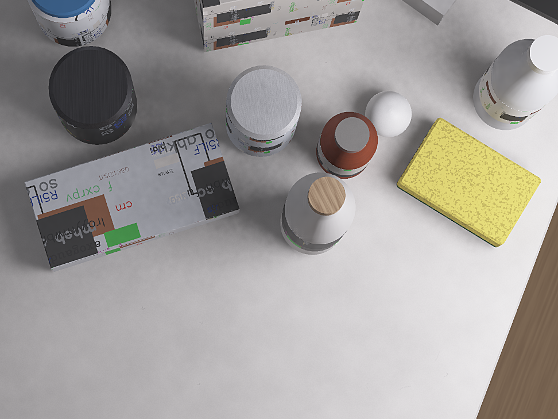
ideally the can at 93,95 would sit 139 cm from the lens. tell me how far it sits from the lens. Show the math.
True span ~ 7.3 cm
Opposite edges: (53, 106), (133, 85)
Span in pixels = sqrt((133 - 53)**2 + (106 - 85)**2) = 83 px
Focal length ~ 1900 px
Depth = focal length * true span / span in pixels = 1900 * 7.3 / 83 = 167.1 cm
